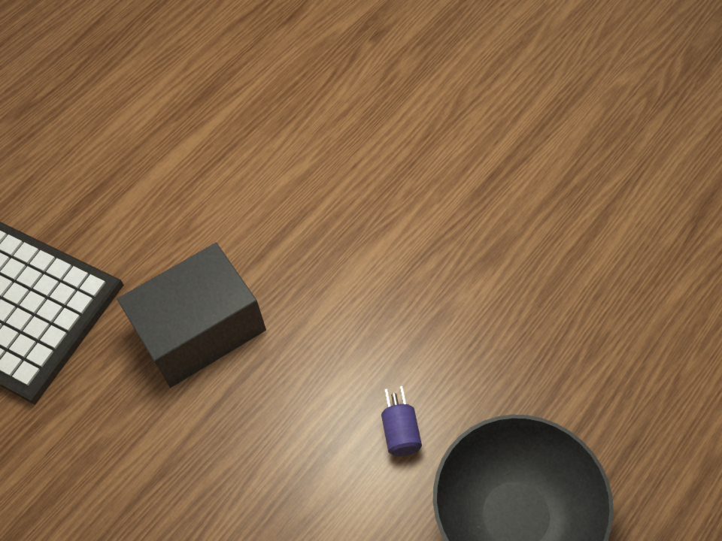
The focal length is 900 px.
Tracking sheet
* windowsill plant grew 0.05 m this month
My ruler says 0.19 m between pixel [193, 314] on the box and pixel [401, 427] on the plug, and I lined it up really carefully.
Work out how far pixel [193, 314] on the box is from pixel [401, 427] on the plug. 0.19 m
